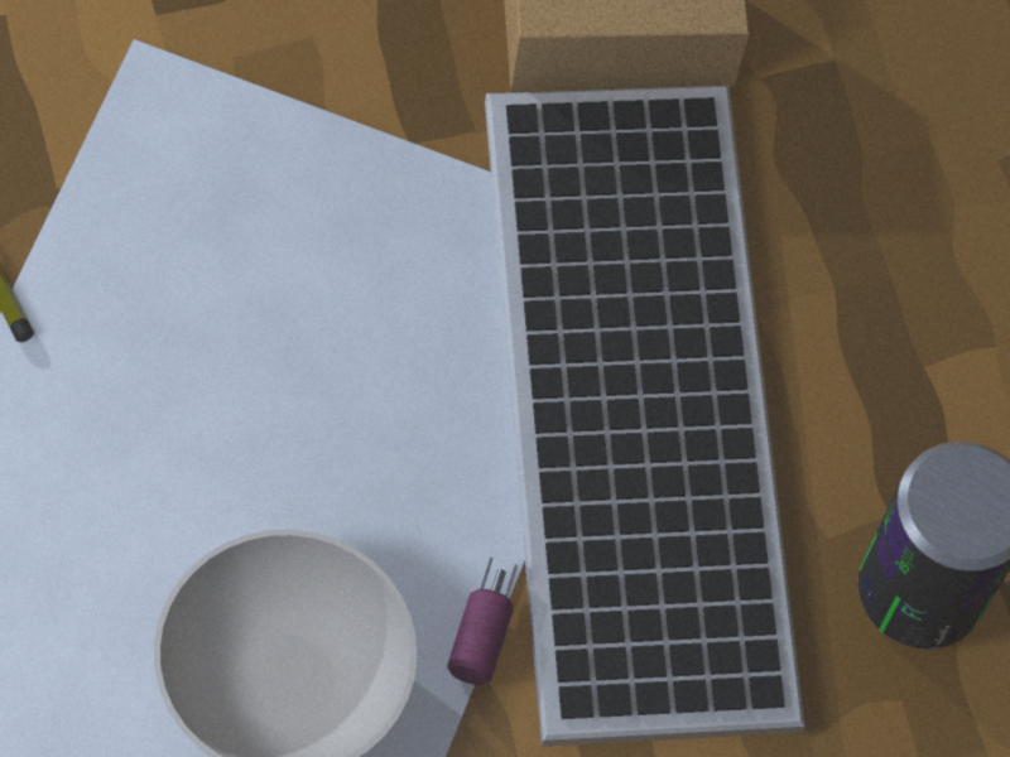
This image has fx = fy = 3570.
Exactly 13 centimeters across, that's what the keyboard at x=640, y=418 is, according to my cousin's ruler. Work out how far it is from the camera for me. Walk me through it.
True size = 13.0 cm (from the question)
Endpoints: (513, 424), (765, 402)
Apparent size = sqrt((765 - 513)^2 + (424 - 402)^2) = 253 px
Distance from the camera = focal length * true size / apparent size = 3570 * 13.0 / 253 = 183.4 cm
